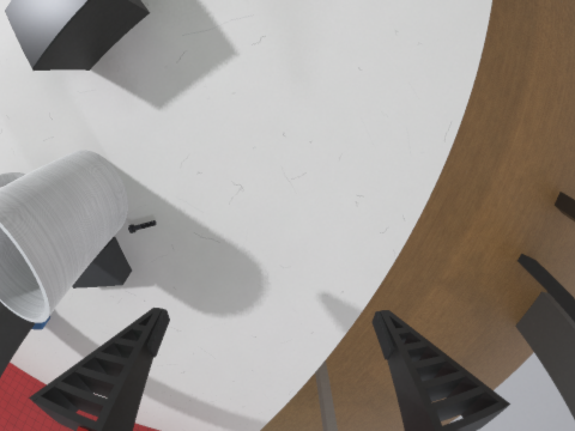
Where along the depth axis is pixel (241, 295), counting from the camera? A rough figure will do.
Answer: around 21 centimetres
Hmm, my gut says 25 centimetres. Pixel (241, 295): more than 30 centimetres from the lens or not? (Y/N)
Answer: N
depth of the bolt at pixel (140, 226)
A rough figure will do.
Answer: around 17 centimetres
